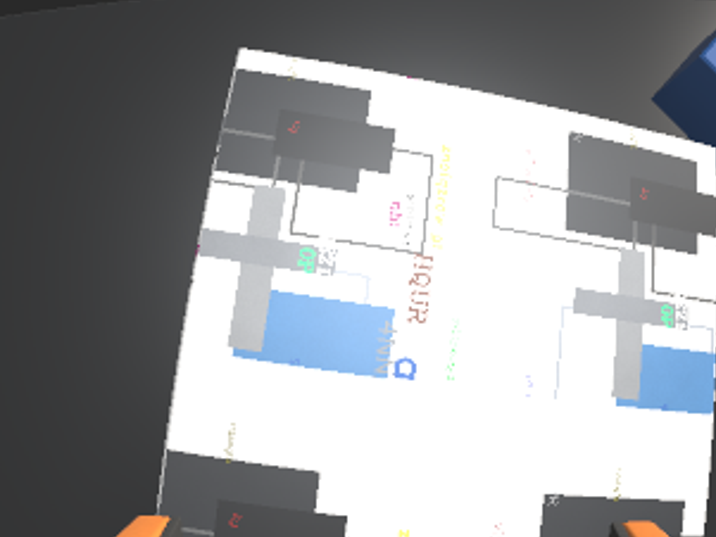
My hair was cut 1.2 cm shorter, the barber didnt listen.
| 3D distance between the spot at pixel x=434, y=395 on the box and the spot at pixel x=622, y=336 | 6.5 cm. |
